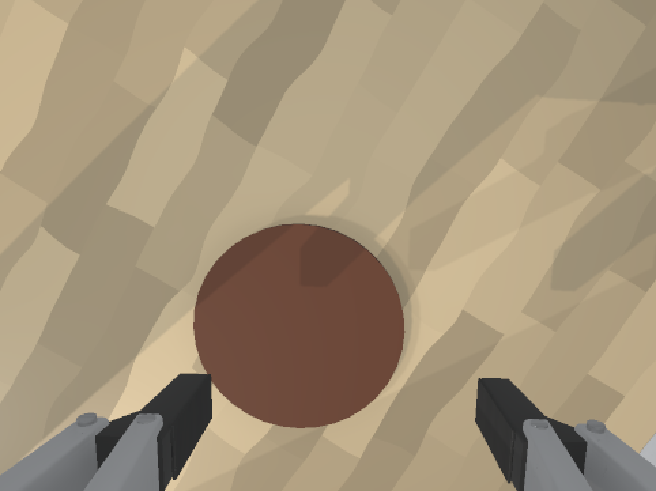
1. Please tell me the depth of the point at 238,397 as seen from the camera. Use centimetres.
around 20.5 centimetres
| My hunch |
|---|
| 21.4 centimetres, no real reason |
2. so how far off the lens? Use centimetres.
around 20.5 centimetres
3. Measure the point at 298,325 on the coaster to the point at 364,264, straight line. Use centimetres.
around 3.8 centimetres
